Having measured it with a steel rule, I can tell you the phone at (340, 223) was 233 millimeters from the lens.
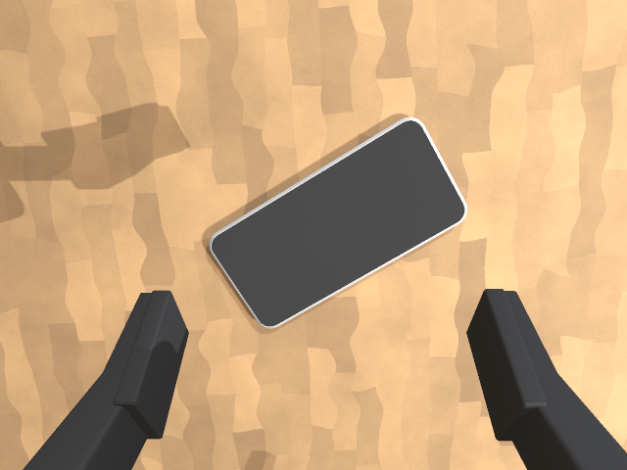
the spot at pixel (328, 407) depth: 264 millimeters
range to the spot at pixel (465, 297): 248 millimeters
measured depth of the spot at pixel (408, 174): 227 millimeters
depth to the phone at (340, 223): 233 millimeters
